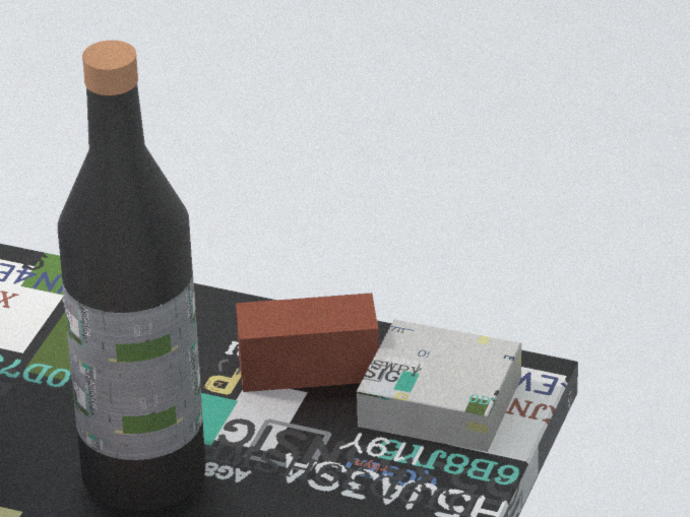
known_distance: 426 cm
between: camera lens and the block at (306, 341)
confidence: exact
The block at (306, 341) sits 426 cm from the camera.
